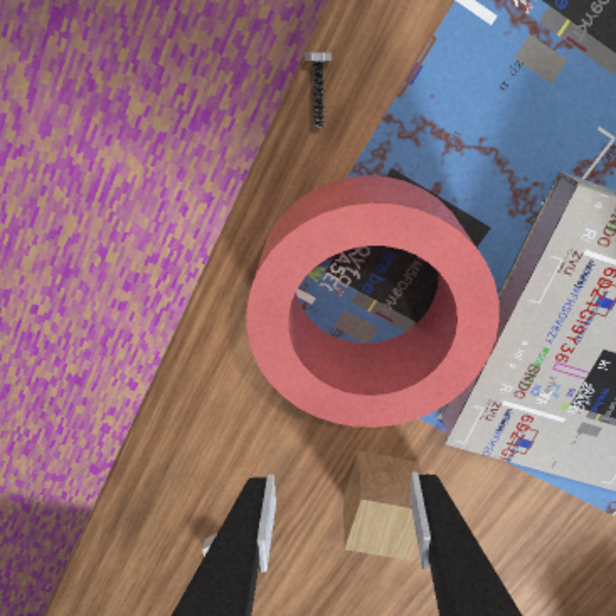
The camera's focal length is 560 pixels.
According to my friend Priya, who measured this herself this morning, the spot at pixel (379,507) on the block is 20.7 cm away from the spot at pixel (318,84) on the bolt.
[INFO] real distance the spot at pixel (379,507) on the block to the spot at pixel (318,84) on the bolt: 20.7 cm
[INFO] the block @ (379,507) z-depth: 29.1 cm
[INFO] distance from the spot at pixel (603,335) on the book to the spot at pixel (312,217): 15.1 cm
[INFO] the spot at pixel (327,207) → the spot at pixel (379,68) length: 6.7 cm
